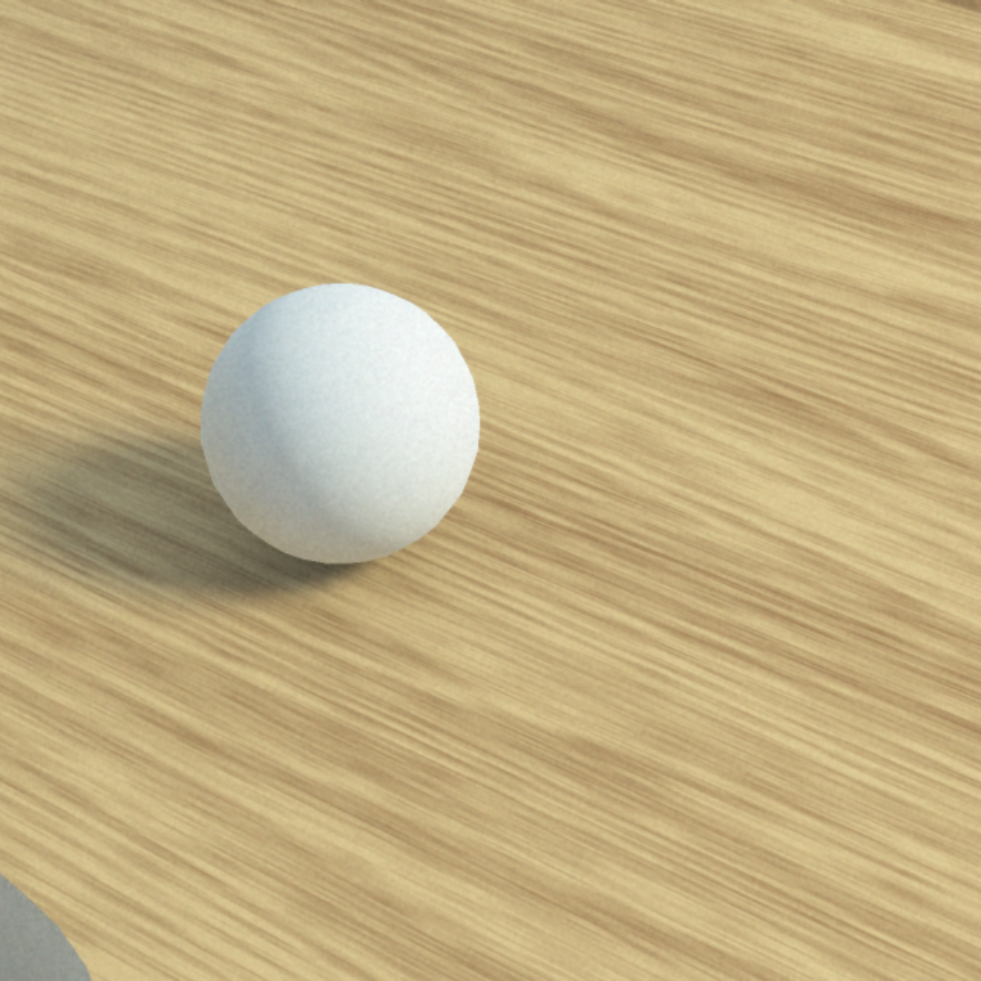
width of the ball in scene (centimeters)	4
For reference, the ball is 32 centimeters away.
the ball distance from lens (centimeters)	32
